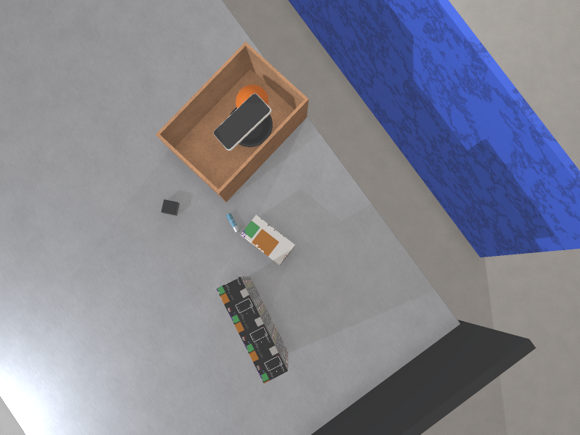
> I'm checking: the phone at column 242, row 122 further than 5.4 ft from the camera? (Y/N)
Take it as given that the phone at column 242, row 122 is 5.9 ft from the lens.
Y
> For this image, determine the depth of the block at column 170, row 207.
6.2 ft
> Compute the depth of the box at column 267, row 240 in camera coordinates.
6 ft
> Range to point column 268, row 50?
9.7 ft
